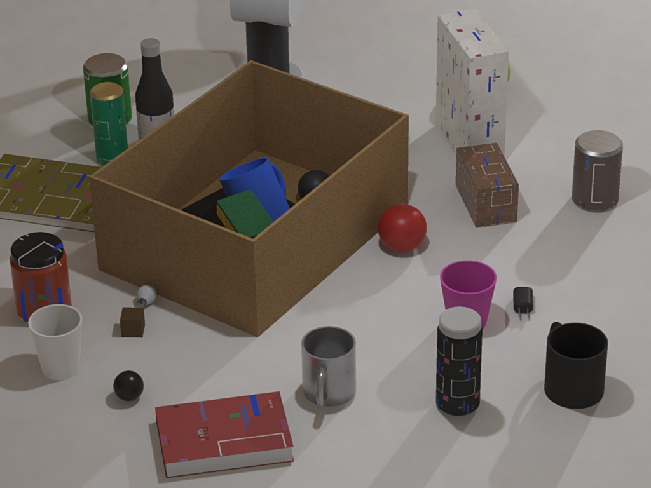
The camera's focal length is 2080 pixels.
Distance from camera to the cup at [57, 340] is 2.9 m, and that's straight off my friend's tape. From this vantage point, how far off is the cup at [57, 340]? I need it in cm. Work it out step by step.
Depth = 290.0 cm, as given
Answer: 290.0 cm
